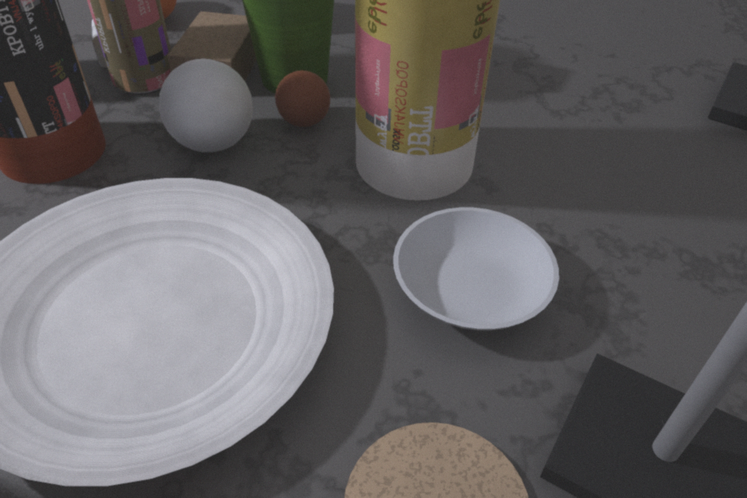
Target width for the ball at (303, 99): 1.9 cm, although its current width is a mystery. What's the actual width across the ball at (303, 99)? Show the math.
Distance ≈ 49.9 cm
Edges: (275, 98), (329, 98)
Apparent size = 329 - 275 = 54 px
Focal length ≈ 660 px
Physical size = distance × apparent size / focal length = 49.9 × 54 / 660 = 4.1 cm
